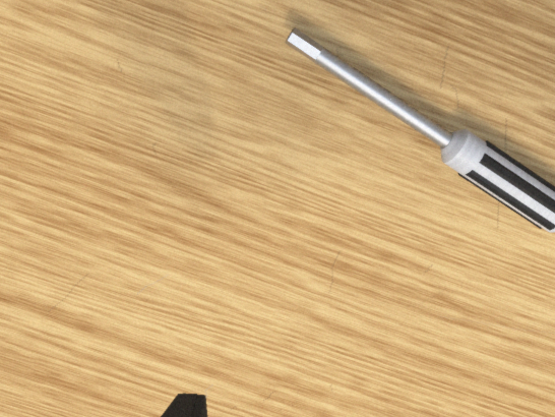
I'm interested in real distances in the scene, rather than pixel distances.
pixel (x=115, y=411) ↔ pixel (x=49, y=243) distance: 76 mm
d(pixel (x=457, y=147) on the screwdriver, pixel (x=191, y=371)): 129 mm
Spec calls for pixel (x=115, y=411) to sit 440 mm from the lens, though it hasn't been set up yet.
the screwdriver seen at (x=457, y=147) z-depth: 178 mm
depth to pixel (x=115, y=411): 240 mm
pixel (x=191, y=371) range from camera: 230 mm
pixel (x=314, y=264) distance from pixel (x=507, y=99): 82 mm
